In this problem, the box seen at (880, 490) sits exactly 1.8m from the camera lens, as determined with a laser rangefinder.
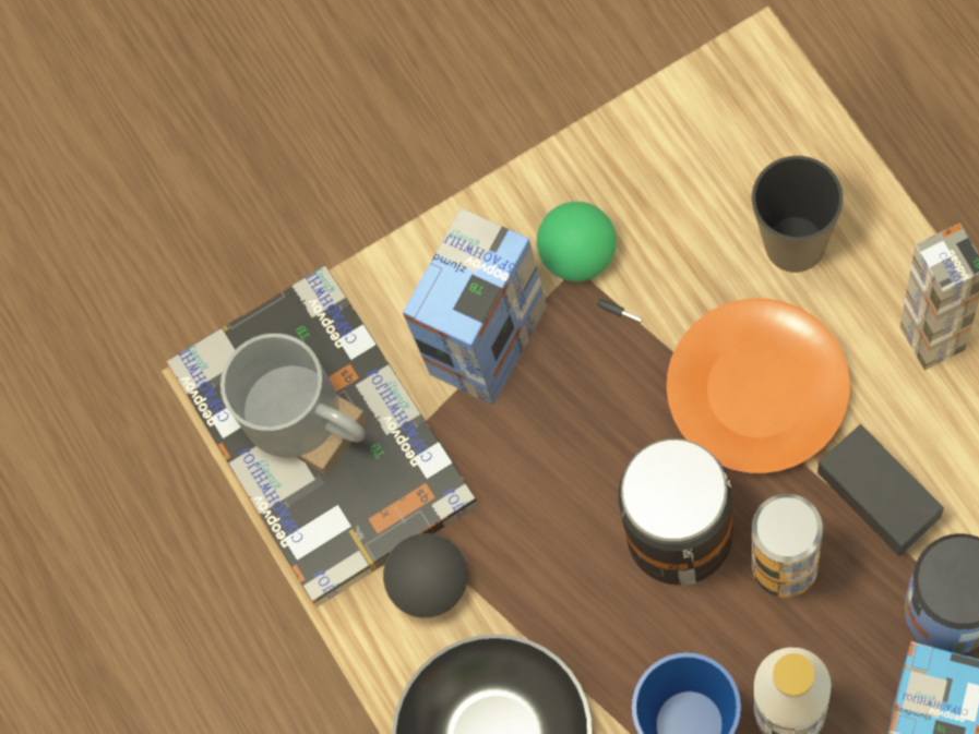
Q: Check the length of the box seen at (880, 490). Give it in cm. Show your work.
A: Depth = 180.0 cm, as given
Edges: (836, 446), (923, 533)
Size in the image = √((923 − 836)² + (533 − 446)²) = 123 px
Focal length ≈ 2320 px
Real size = depth × size in the image / focal length = 180.0 × 123 / 2320 = 9.5 cm
